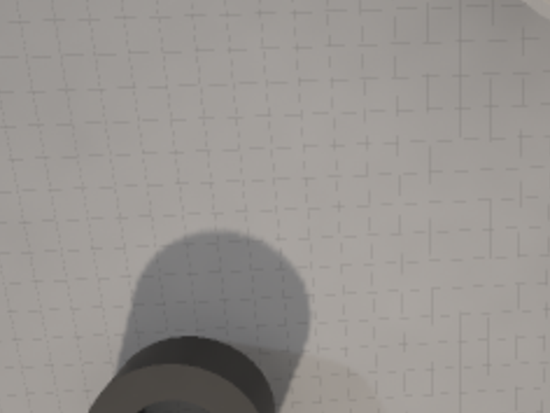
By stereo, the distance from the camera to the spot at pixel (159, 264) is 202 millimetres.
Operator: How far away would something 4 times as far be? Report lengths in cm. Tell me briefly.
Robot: That would be 80.8cm.
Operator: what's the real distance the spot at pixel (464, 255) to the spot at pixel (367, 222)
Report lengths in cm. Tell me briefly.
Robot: 3.8cm
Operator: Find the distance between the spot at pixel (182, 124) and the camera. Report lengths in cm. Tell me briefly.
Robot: Depth: 19.1cm.
